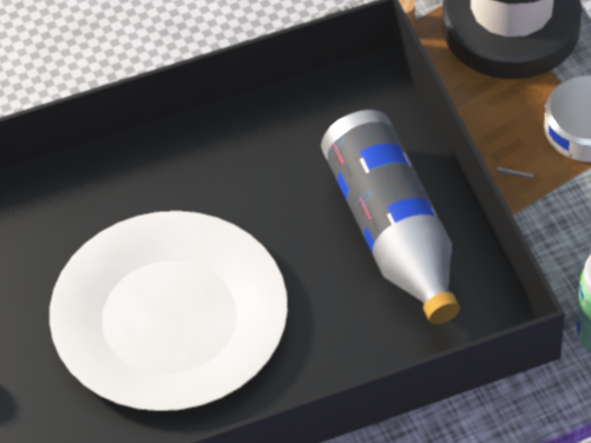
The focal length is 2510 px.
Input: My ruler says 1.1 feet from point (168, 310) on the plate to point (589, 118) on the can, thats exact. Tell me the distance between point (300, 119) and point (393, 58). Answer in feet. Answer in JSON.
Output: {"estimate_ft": 0.3}
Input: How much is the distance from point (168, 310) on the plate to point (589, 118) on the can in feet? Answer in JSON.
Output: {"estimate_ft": 1.1}
